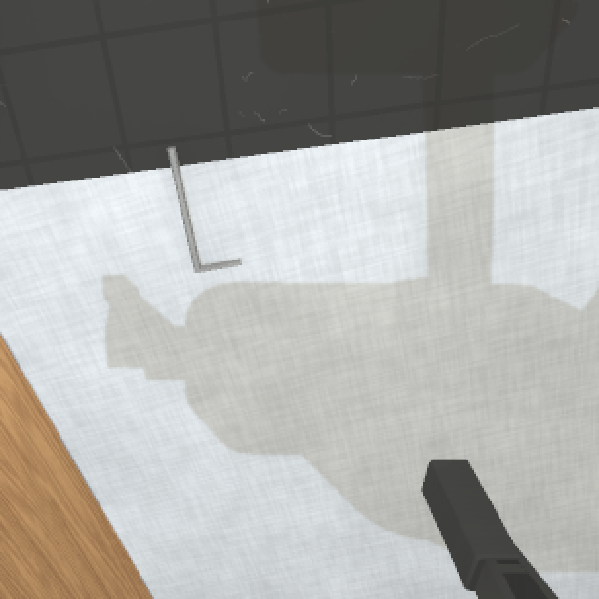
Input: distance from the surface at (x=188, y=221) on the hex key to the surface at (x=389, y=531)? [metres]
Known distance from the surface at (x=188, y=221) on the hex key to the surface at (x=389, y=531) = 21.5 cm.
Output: 0.215
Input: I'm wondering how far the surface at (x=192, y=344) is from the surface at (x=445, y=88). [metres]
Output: 0.143
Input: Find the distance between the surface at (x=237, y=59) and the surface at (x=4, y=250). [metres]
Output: 0.118
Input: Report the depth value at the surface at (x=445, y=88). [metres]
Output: 0.221
